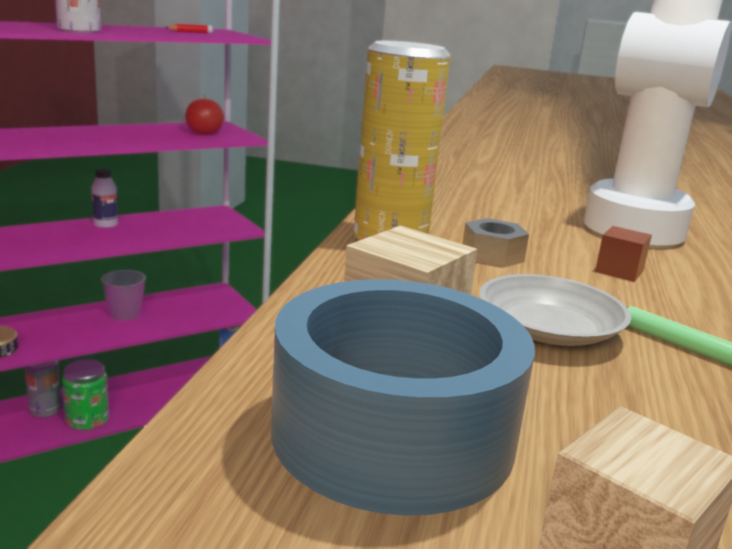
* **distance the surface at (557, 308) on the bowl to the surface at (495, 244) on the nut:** 3 in
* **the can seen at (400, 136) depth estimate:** 19 in
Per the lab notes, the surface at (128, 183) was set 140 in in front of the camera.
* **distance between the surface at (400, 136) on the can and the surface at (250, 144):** 46 in
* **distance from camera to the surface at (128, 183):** 140 in
